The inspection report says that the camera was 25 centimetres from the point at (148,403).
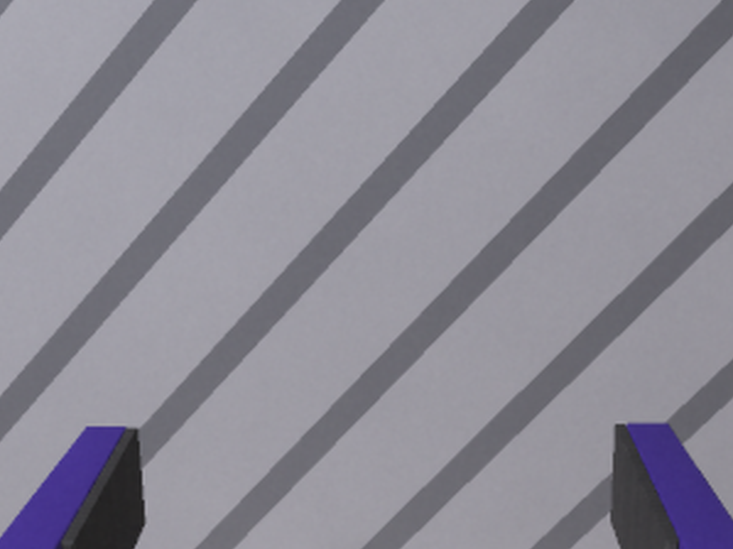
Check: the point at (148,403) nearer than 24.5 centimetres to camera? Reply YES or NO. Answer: NO.
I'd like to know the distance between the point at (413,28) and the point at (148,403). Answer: I get 11 centimetres.
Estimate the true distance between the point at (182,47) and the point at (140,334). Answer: I get 6.9 centimetres.
